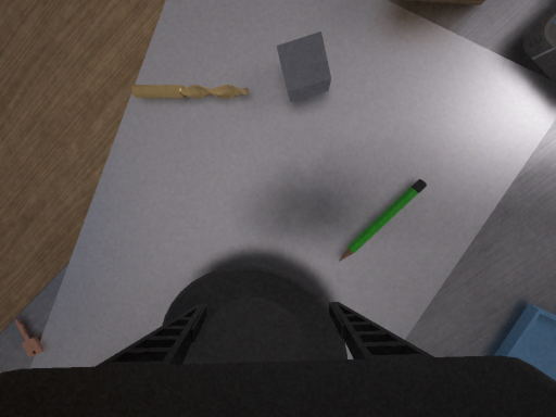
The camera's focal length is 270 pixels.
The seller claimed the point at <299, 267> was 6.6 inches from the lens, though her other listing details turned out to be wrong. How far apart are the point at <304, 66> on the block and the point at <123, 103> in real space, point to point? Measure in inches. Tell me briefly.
approx 48.4 inches
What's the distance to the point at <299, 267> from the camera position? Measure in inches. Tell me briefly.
10 inches, roughly.
